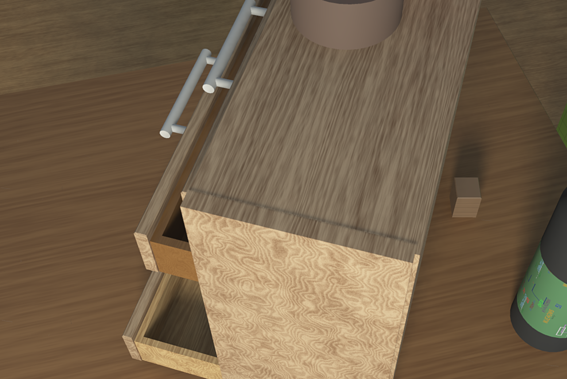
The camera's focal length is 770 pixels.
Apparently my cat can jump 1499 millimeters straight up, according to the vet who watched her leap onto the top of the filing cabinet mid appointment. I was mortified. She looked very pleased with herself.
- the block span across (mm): 44
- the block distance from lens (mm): 996
